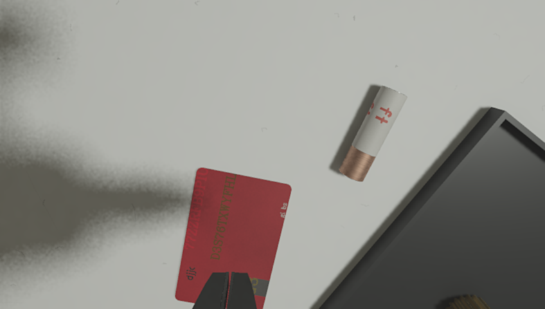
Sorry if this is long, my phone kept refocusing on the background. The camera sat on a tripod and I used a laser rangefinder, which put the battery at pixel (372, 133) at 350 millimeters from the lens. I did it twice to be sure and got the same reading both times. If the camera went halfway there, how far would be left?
175 millimeters.

